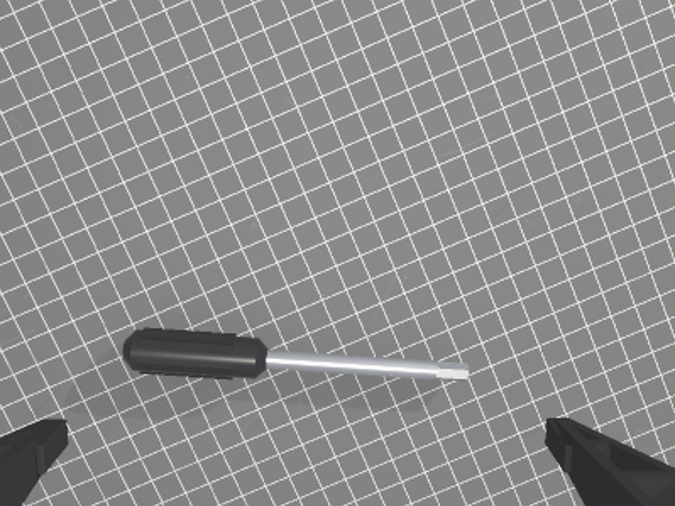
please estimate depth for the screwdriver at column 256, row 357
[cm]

22.1 cm

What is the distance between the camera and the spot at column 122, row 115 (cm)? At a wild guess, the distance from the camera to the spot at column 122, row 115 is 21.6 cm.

22.3 cm

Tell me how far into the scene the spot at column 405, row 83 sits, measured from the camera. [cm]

22.3 cm

